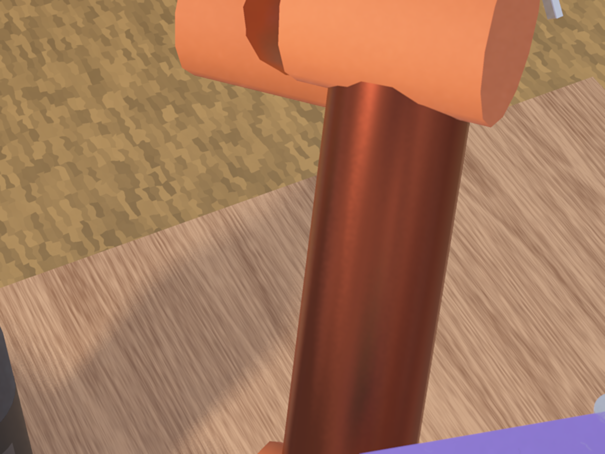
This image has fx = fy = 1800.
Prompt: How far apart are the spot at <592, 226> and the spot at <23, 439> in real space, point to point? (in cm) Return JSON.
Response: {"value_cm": 46}

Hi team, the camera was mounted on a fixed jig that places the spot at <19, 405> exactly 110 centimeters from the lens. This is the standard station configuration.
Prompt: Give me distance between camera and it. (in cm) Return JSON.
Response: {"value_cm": 110}

